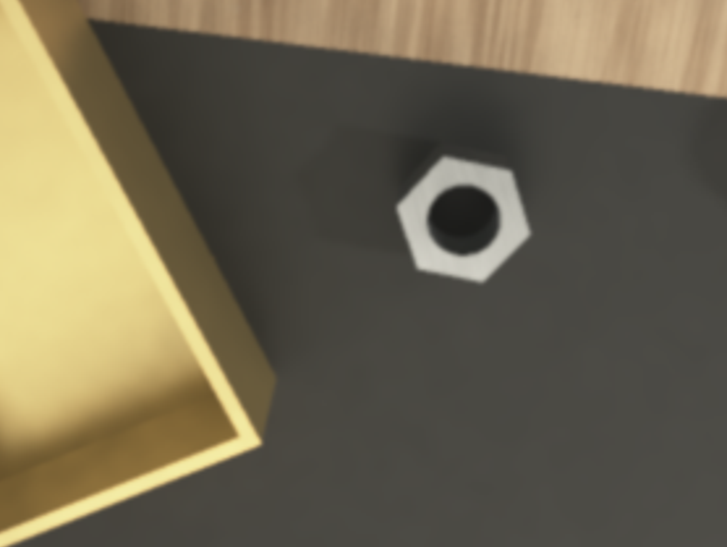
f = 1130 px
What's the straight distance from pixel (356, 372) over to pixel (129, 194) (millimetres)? 93
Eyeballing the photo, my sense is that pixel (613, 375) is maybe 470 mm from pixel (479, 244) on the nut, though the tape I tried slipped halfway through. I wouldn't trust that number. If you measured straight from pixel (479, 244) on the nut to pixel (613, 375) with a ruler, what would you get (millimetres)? 63
